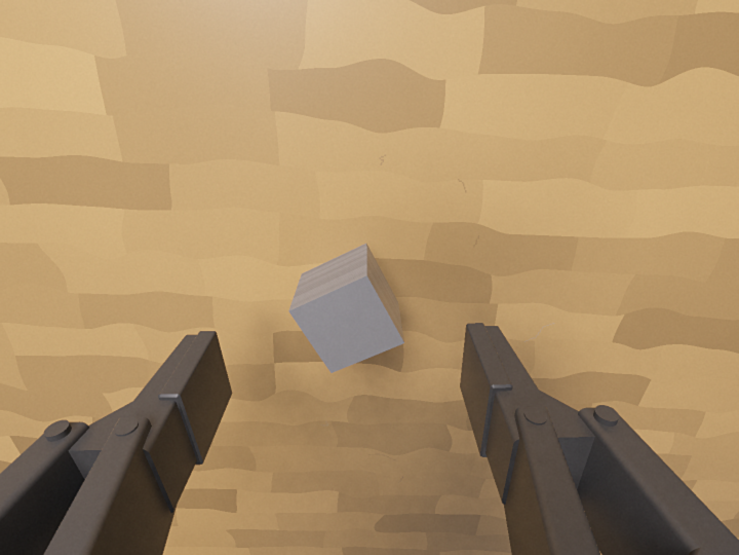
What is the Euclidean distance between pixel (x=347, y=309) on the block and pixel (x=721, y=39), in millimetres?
about 138mm
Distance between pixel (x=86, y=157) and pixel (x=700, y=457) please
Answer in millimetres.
about 297mm
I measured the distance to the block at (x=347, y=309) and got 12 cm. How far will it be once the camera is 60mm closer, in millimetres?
60mm
